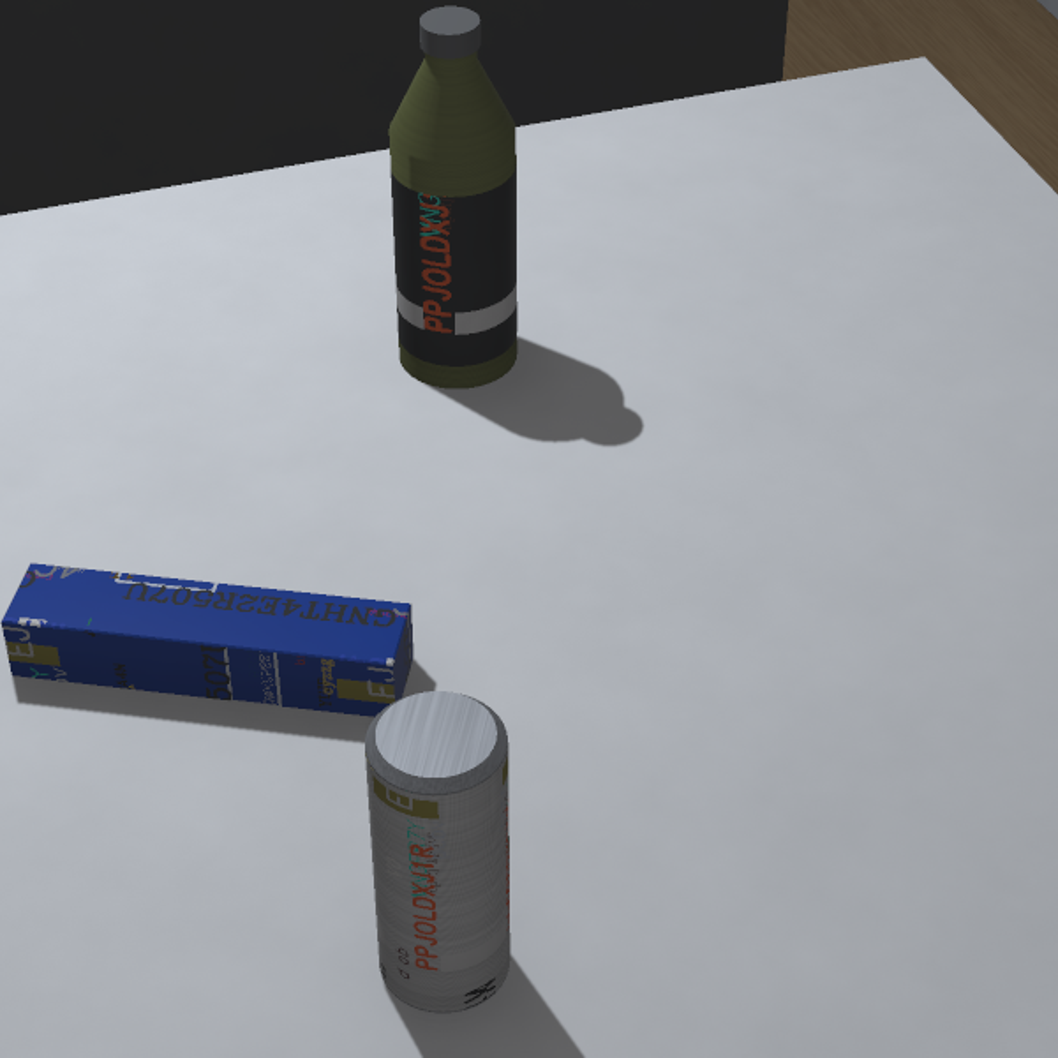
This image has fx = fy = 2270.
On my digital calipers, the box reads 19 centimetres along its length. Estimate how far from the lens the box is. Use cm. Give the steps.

True span = 19.0 cm (your figure)
Edges: (4, 617), (411, 662)
Span in pixels = √((411 − 4)² + (662 − 617)²) = 409 px
Distance from the camera = focal length × true span ÷ span in pixels = 2270 × 19.0 ÷ 409 = 105.5 cm
